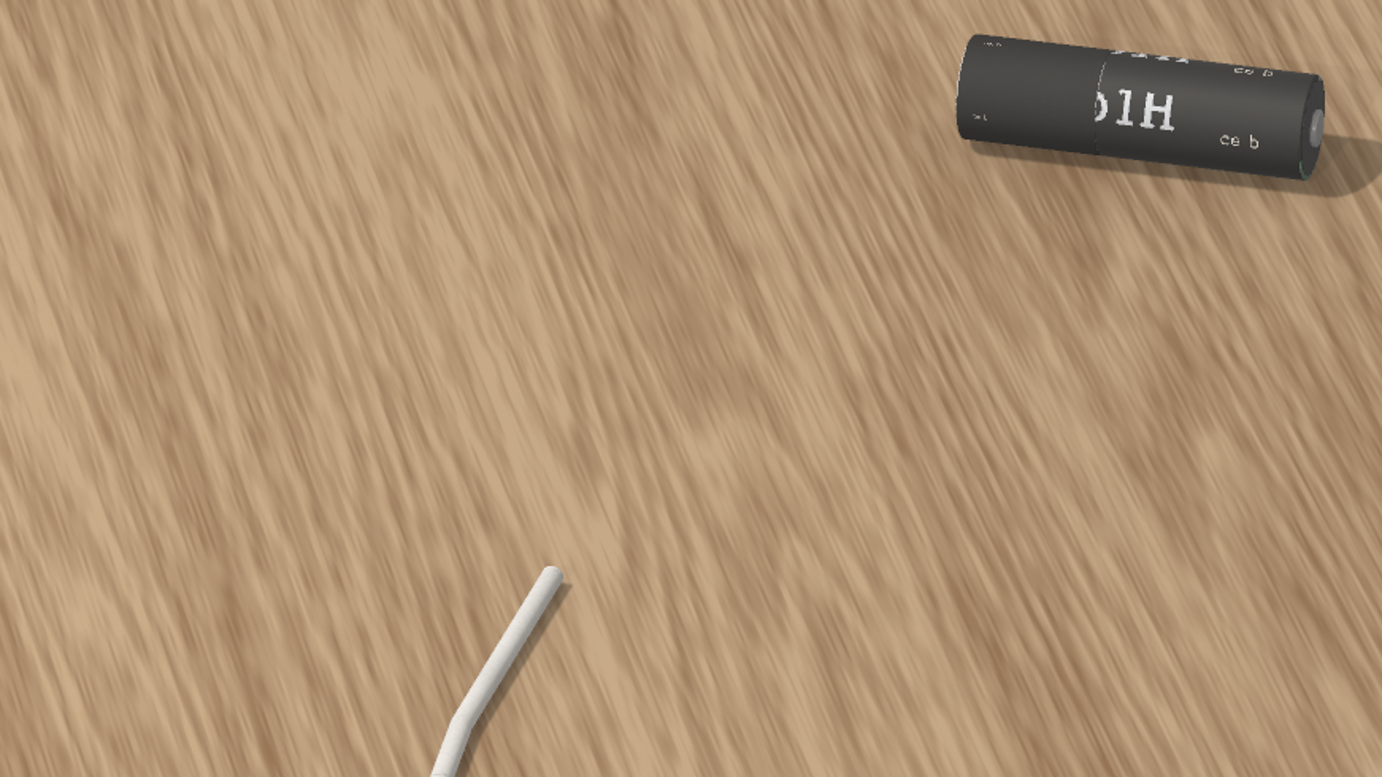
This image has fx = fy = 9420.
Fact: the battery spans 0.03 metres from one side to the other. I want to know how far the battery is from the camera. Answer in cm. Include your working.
Physical size = 3.0 cm (your figure)
Opposite edges: (1134, 159), (1146, 54)
Size in the image = √((1146 − 1134)² + (159 − 54)²) = 106 px
Distance = focal length × physical size ÷ size in the image = 9420 × 3.0 ÷ 106 = 266.6 cm
